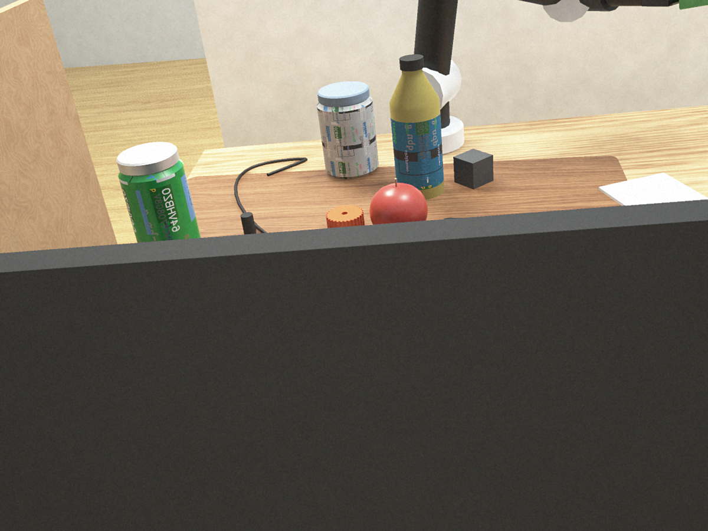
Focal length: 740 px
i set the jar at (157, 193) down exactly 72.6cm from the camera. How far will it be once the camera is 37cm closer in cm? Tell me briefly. Going by the figure you gave, it's 35.6cm.
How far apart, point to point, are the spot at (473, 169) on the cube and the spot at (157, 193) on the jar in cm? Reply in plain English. Straight-line distance, the spot at (473, 169) on the cube to the spot at (157, 193) on the jar: 37.3cm.
